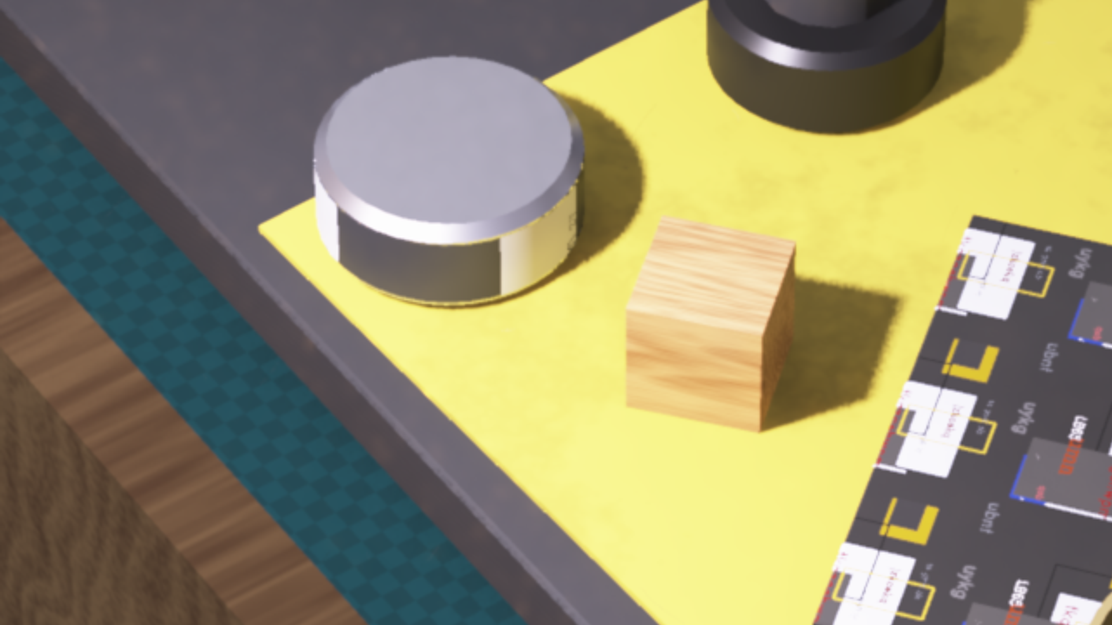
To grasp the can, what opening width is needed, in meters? Approximately 0.08 metres.
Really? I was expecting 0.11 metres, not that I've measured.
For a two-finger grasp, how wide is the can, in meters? Approximately 0.08 metres.
